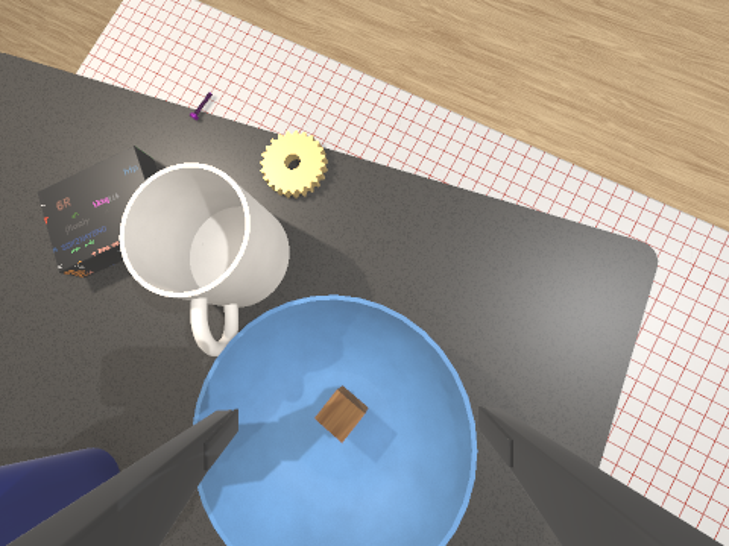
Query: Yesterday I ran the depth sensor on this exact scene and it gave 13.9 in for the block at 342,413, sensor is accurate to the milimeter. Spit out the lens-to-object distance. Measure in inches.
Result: 13.9
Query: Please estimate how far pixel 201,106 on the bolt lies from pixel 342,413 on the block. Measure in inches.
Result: 14
